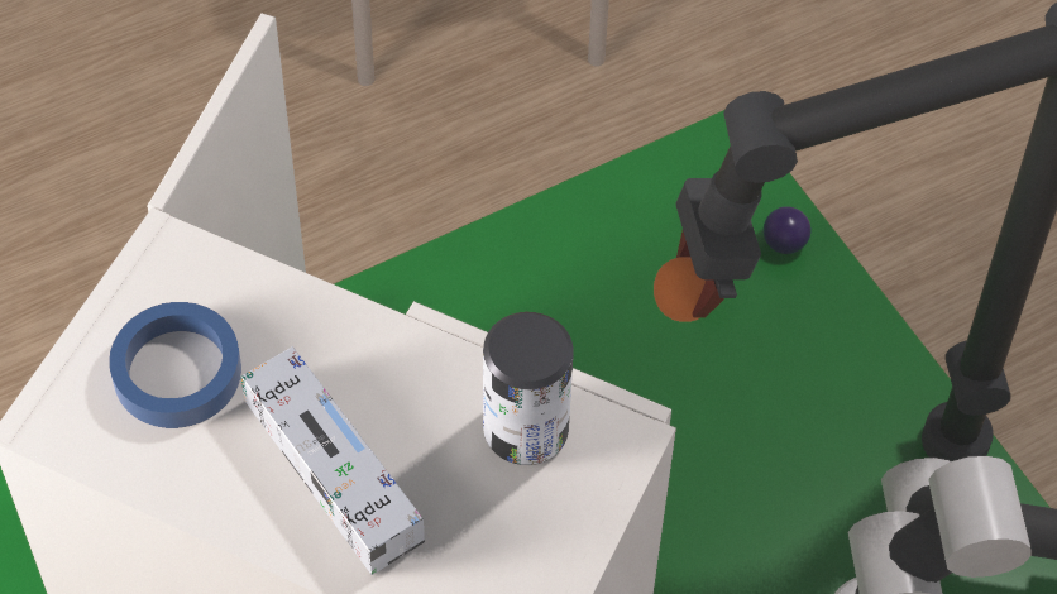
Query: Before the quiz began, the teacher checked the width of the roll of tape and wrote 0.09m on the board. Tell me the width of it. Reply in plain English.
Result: It's 0.09m.
